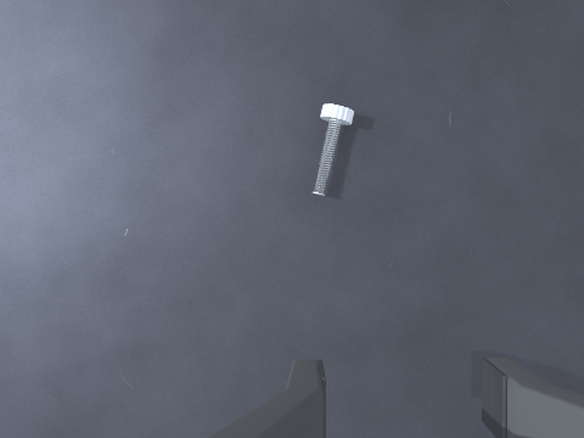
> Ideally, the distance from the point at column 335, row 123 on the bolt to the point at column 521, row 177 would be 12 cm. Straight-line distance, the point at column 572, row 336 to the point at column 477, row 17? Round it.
I get 13 cm.
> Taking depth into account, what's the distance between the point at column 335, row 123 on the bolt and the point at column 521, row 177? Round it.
Somewhere around 8 cm.
